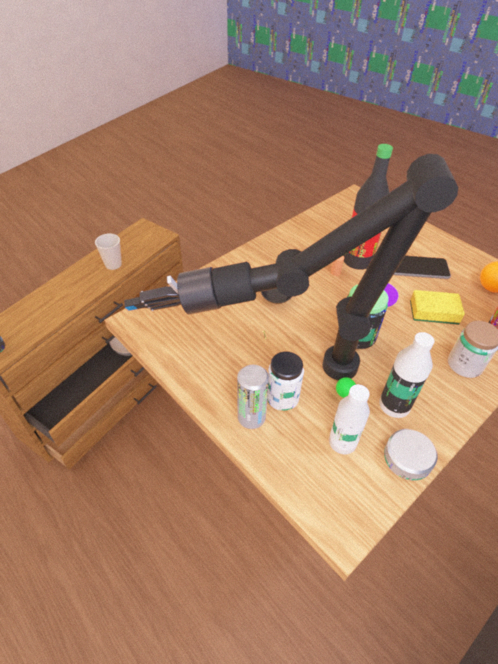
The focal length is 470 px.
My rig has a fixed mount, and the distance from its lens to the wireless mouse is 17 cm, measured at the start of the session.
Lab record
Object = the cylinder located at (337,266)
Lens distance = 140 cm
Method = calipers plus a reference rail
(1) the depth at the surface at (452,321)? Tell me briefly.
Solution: The range from the camera to the surface at (452,321) is 129.1 cm.
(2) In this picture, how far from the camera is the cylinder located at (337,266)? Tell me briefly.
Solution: The distance from the camera to the cylinder located at (337,266) is 140 cm.
